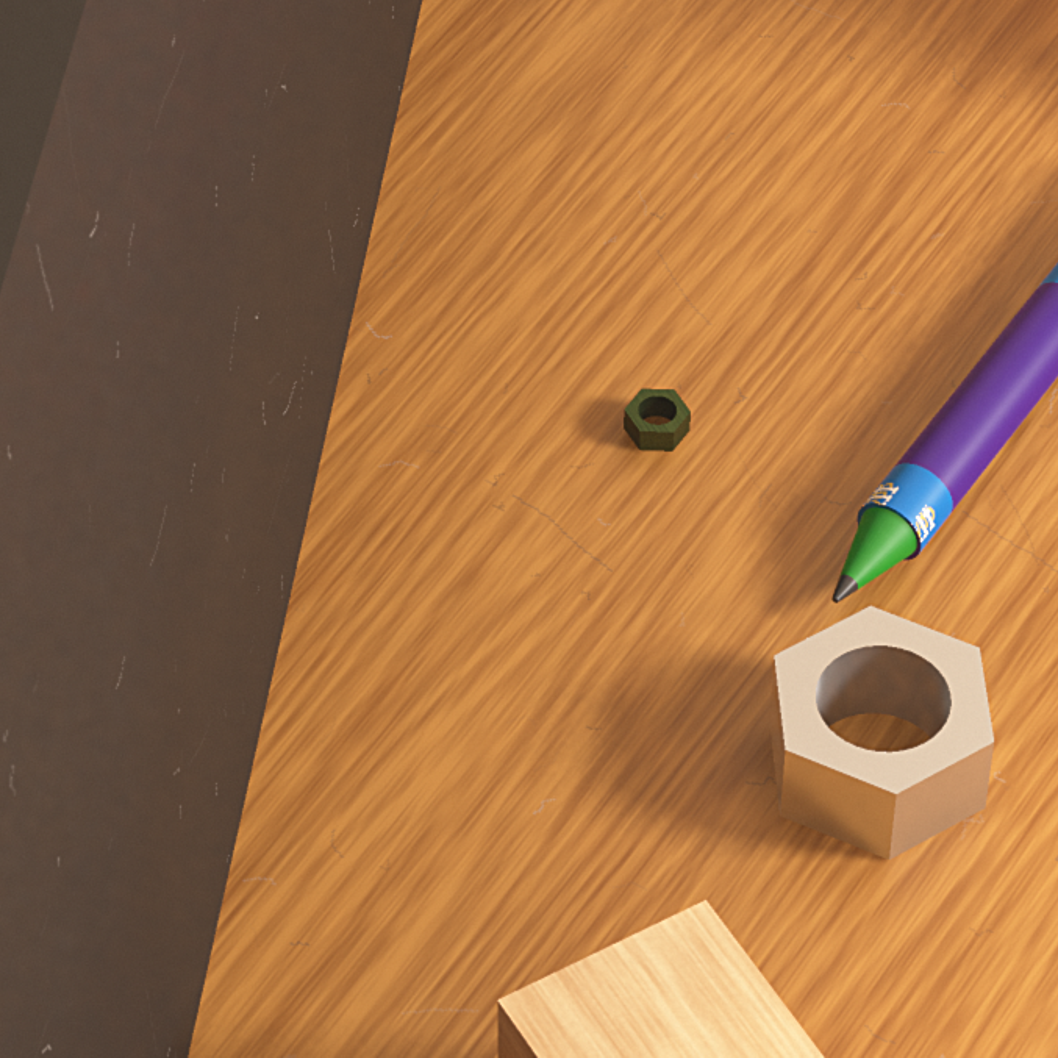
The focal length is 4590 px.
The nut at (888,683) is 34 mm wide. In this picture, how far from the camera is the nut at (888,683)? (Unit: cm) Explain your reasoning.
Real size ≈ 3.4 cm (your figure)
Endpoints: (773, 745), (989, 720)
Apparent size = √((989 − 773)² + (745 − 720)²) = 217 px
Distance from the camera = focal length × real size / apparent size = 4590 × 3.4 / 217 = 71.9 cm
